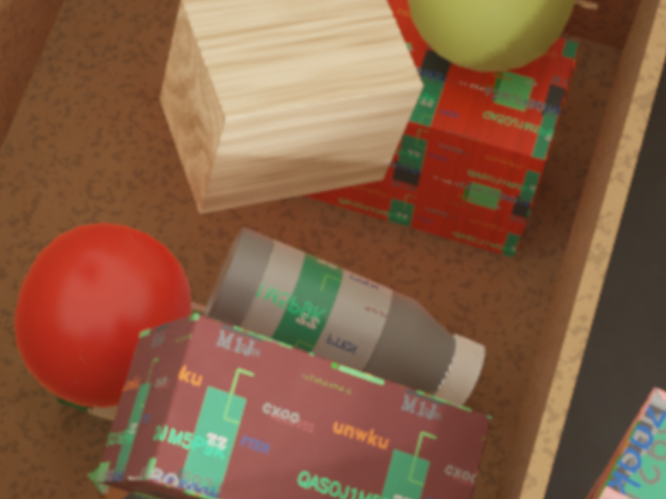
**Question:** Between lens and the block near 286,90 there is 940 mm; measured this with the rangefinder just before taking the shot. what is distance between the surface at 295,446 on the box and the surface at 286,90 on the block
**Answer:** 198 mm

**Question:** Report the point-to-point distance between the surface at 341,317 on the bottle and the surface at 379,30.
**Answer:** 167 mm

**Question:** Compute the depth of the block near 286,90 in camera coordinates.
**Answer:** 940 mm

